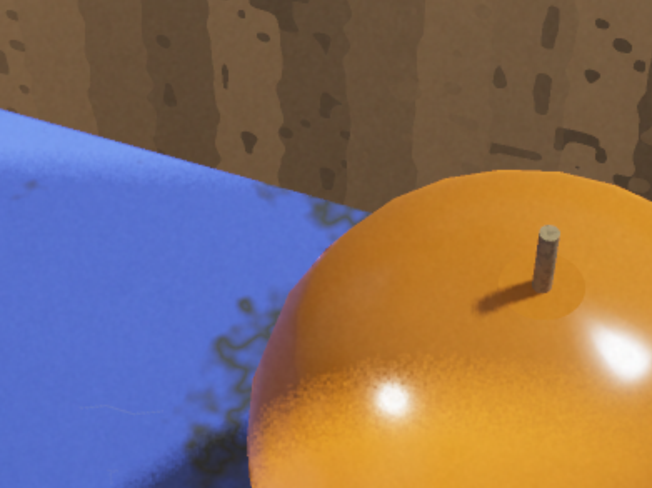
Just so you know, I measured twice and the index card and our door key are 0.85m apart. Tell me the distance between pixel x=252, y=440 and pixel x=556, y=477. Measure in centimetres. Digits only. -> 4.7
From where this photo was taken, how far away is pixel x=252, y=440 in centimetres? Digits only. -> 26.1
